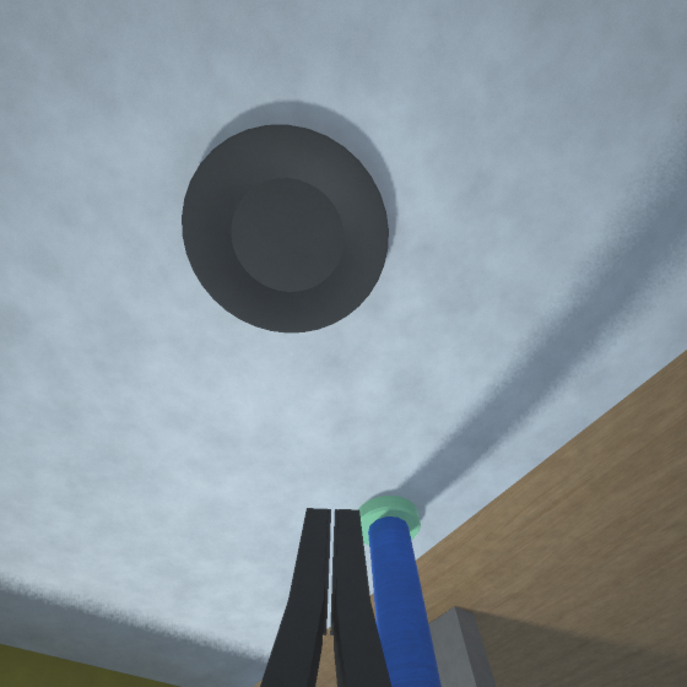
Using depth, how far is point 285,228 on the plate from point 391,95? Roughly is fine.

0.14 meters

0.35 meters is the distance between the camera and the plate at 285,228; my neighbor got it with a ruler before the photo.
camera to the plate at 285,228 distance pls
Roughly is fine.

0.35 meters

